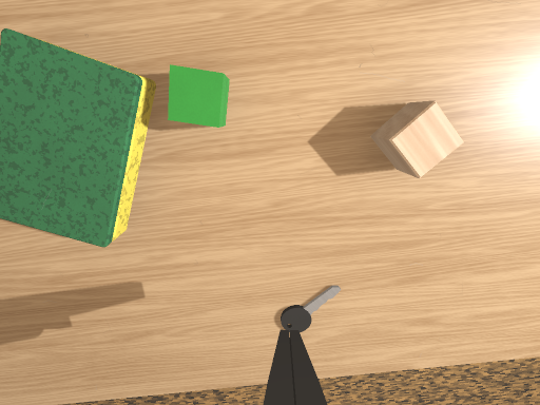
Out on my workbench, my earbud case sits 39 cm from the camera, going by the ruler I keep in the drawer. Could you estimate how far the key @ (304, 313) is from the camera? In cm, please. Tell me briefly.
Approximately 20.5 cm.
